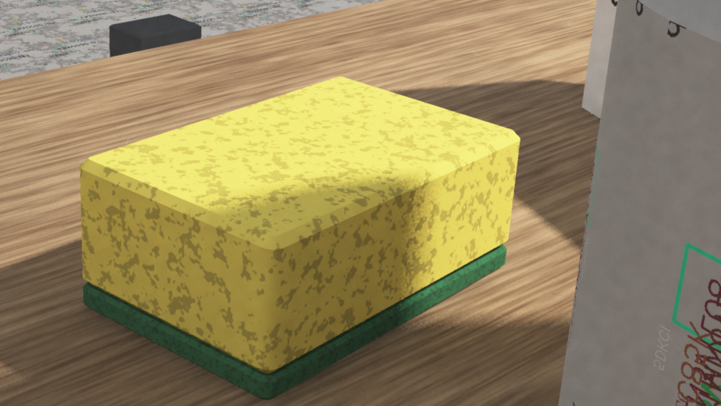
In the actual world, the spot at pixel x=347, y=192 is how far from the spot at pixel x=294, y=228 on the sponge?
around 2.3 centimeters
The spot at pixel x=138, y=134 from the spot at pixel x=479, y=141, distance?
around 14 centimeters
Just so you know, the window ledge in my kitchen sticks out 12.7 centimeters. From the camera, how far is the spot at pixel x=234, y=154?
around 29.5 centimeters
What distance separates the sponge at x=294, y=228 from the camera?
around 26 centimeters
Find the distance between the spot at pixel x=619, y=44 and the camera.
around 15.6 centimeters
